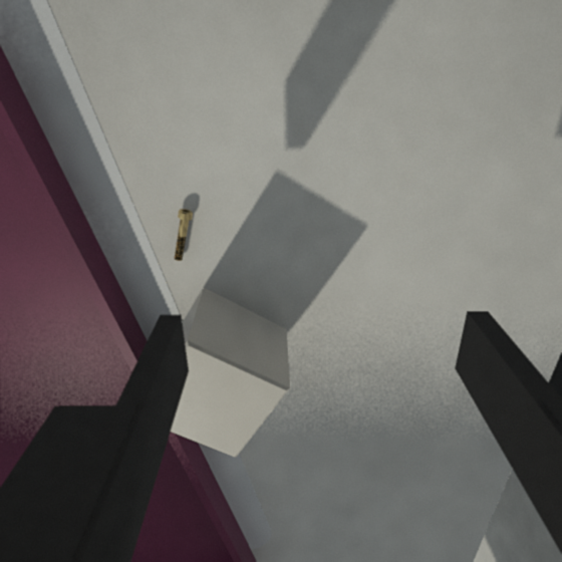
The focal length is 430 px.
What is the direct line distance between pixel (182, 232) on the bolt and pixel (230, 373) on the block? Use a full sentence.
The 3D distance between pixel (182, 232) on the bolt and pixel (230, 373) on the block comes to 4.9 cm.

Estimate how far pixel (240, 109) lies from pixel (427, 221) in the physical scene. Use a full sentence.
A straight line from pixel (427, 221) to pixel (240, 109) would be 7.1 cm long.

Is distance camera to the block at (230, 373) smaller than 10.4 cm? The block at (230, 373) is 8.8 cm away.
Yes

